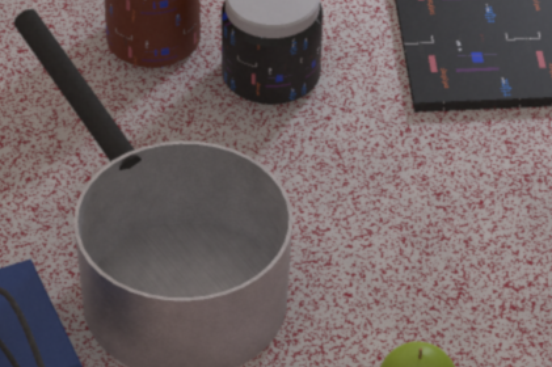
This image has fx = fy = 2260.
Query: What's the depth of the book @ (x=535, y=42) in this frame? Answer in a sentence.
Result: The distance from the camera to the book @ (x=535, y=42) is 2.02 meters.
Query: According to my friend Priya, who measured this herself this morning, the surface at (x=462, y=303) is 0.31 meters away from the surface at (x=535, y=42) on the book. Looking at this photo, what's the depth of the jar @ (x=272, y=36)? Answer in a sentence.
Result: Measured from the camera, the jar @ (x=272, y=36) is 1.9 meters away.
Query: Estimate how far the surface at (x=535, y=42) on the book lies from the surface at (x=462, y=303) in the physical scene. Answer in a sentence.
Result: From the surface at (x=535, y=42) on the book to the surface at (x=462, y=303) it is 0.31 meters.
